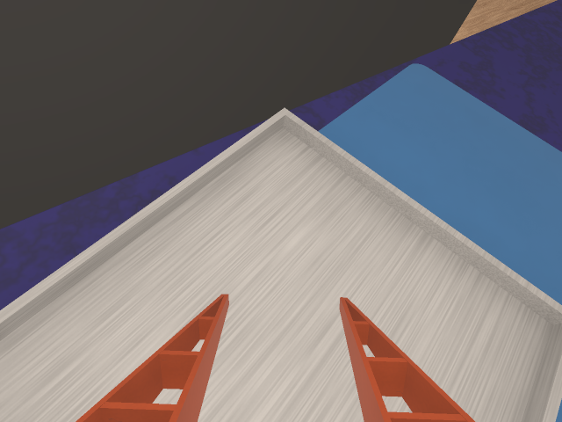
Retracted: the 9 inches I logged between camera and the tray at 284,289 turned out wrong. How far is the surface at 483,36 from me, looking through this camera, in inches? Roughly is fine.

15 inches.

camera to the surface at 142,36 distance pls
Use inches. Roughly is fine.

20 inches.

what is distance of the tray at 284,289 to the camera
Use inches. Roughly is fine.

7 inches.

